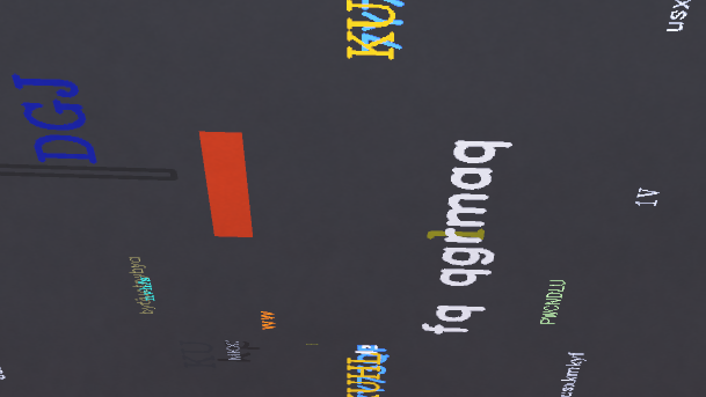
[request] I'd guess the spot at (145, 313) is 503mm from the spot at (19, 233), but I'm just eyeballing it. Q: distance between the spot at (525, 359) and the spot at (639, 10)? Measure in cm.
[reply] 9.9 cm
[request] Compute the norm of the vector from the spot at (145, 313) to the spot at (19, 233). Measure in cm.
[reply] 3.1 cm
